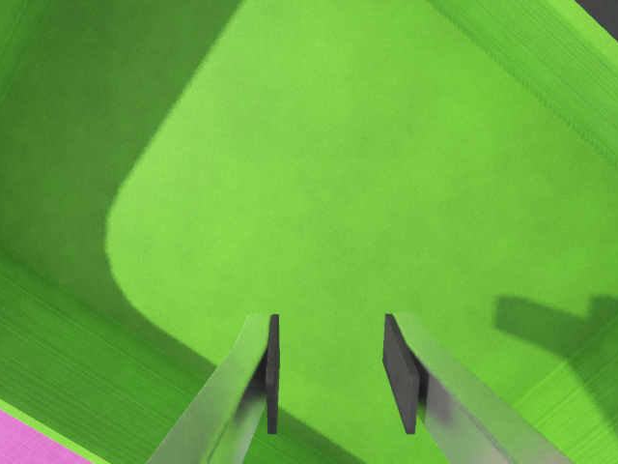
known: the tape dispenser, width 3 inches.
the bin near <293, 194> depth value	8.3 inches.
